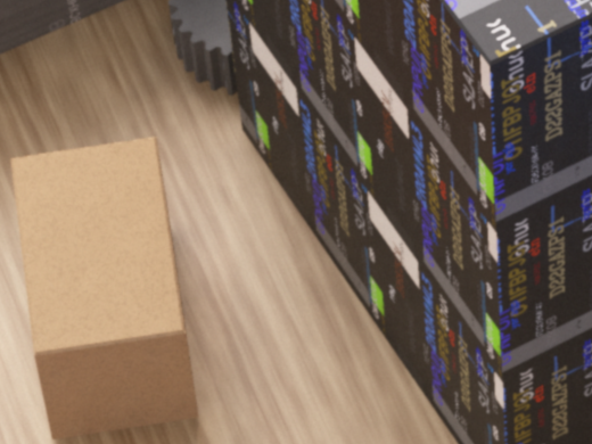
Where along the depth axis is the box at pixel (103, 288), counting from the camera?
approximately 44.1 inches
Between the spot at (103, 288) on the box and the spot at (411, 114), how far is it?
approximately 5.2 inches
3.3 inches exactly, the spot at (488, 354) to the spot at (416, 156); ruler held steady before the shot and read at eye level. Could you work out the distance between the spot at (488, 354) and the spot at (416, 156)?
3.3 inches
